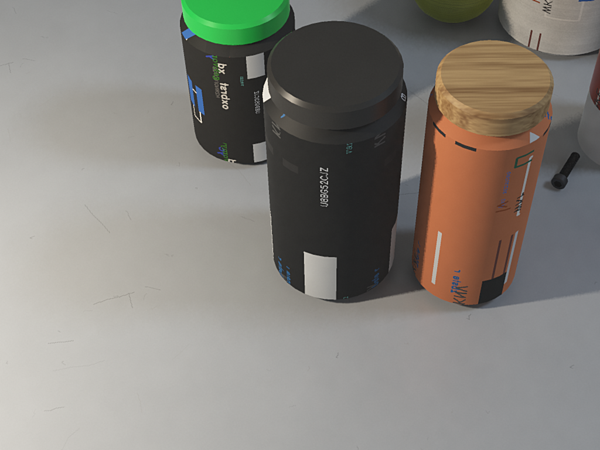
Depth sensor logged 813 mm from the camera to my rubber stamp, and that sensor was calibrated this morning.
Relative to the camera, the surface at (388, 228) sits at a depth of 551 mm.
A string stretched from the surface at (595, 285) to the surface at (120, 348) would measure 274 mm.
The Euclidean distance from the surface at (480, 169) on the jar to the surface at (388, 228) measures 81 mm.
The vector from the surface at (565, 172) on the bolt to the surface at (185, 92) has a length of 260 mm.
